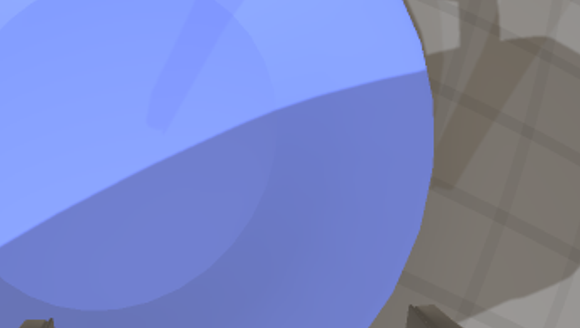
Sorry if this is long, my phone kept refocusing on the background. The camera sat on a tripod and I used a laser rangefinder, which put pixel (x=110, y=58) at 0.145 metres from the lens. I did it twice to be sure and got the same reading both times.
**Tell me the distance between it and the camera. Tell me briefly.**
Along the camera's viewing axis, pixel (x=110, y=58) is 0.145 metres out.

